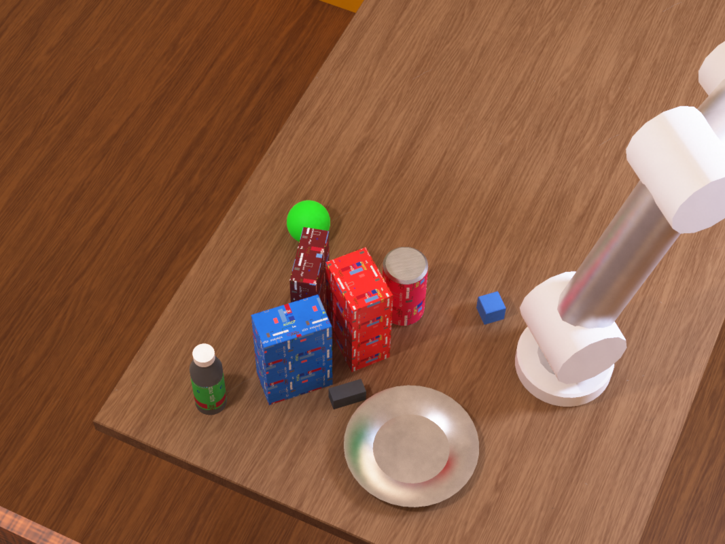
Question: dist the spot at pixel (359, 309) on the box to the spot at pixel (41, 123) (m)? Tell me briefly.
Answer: 1.81 m

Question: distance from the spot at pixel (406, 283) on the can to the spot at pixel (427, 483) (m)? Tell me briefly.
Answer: Close to 0.28 m.

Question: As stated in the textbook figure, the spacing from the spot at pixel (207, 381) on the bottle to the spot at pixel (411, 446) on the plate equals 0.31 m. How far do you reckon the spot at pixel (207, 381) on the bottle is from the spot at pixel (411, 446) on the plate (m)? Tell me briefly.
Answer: Using the given value, 0.31 m.

